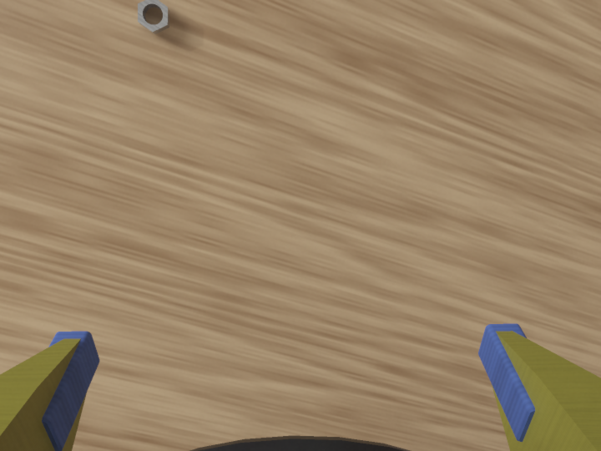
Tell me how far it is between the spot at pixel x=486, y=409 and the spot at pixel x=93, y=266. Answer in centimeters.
About 24 cm

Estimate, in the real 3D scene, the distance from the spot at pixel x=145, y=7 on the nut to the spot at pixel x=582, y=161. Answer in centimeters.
About 23.8 cm

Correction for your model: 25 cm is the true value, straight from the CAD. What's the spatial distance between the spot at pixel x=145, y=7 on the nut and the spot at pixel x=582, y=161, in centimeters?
25 cm

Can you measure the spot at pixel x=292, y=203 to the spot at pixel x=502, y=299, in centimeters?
About 14.2 cm

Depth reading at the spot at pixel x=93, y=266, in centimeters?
About 25.1 cm

